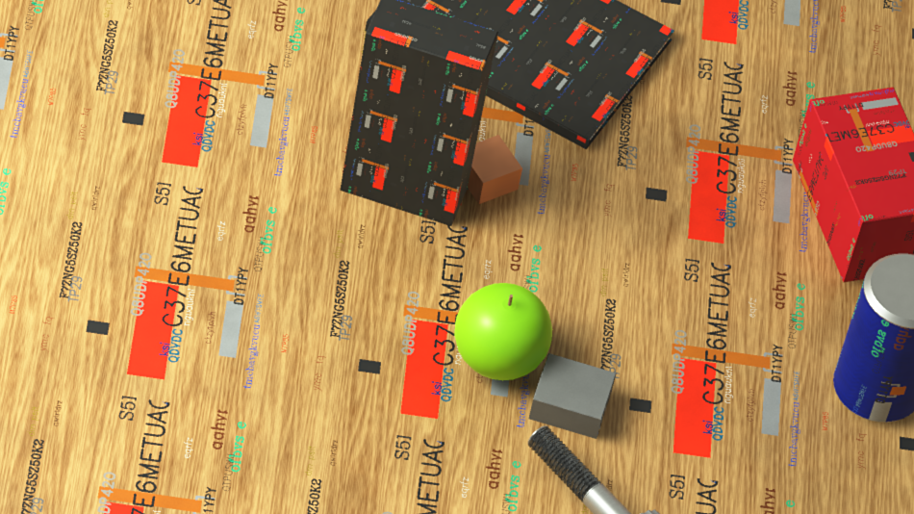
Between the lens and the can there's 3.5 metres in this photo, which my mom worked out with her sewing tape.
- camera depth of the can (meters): 3.5
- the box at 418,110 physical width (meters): 0.1
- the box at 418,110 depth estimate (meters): 3.6
